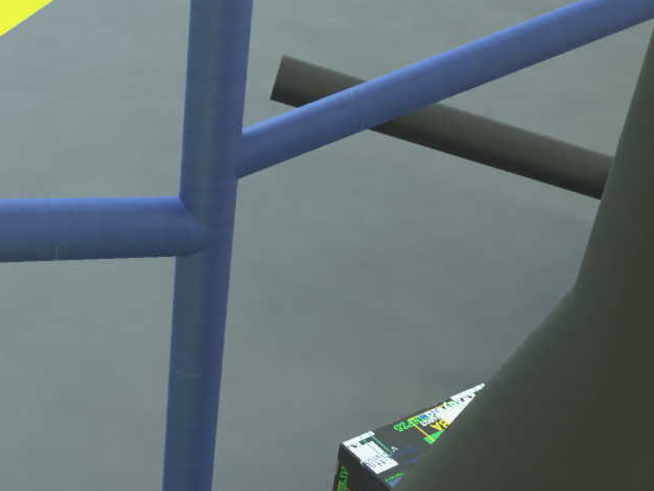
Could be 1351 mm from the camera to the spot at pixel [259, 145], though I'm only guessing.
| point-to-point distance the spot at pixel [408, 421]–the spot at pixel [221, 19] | 287 mm. |
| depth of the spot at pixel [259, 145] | 223 mm. |
